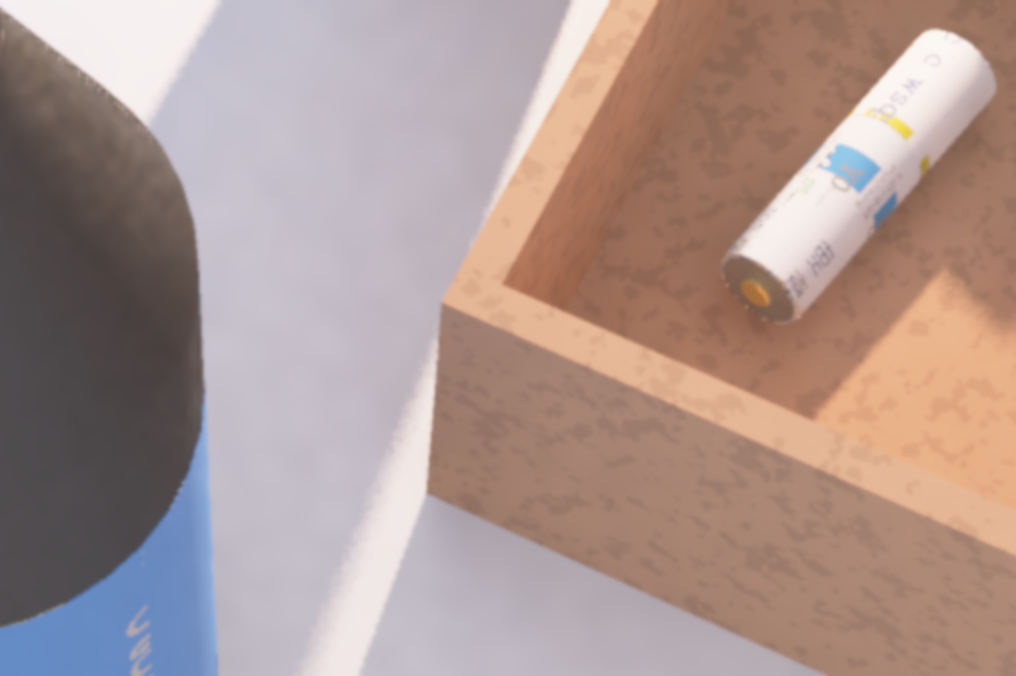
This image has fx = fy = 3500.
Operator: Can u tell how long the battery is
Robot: 68 mm
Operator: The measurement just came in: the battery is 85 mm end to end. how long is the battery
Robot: 85 mm
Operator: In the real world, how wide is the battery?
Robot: 22 mm
